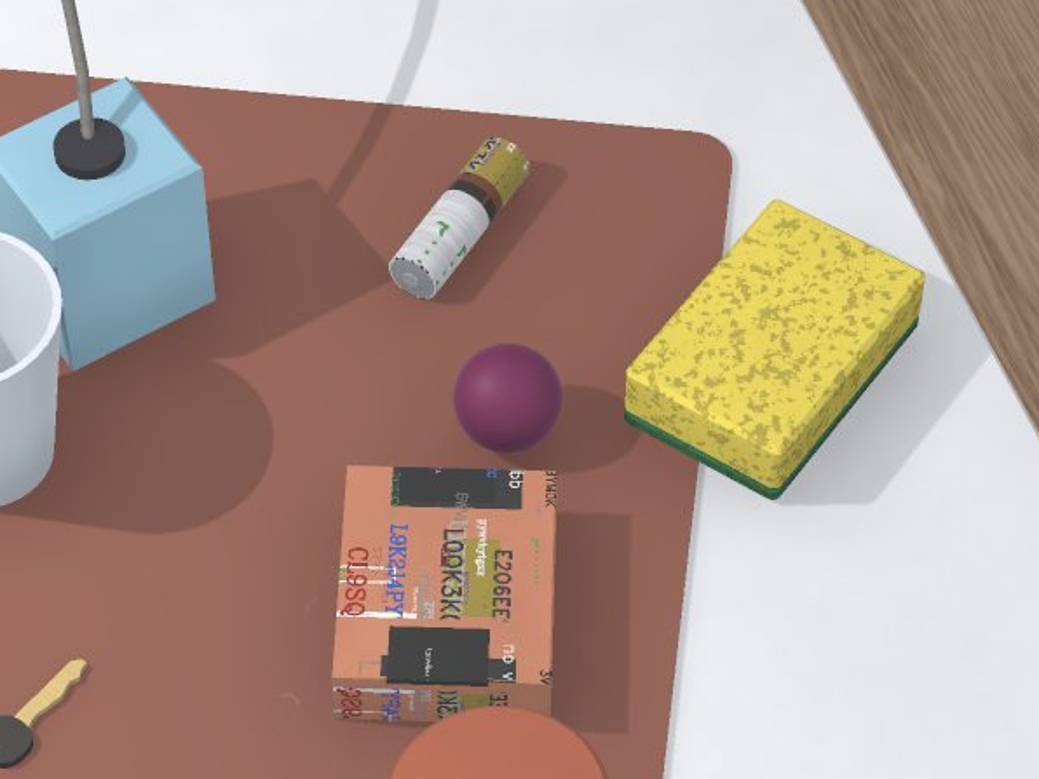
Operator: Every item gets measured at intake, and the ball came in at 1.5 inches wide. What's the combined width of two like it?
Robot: That comes to 3 inches.
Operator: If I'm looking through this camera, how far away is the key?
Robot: It's 46.1 inches away.
